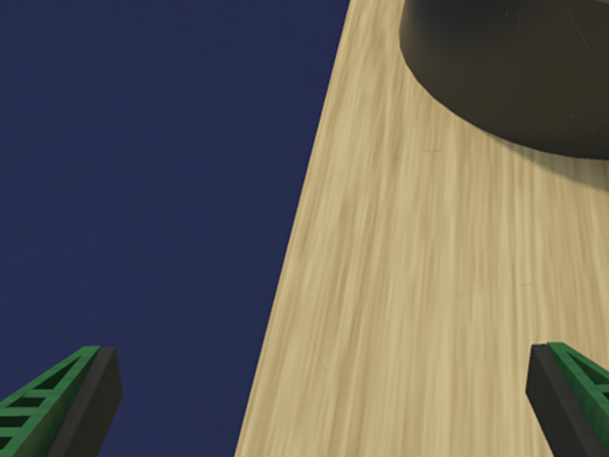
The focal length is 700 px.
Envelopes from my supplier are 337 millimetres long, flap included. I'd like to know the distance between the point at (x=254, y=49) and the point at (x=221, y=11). About 159 millimetres
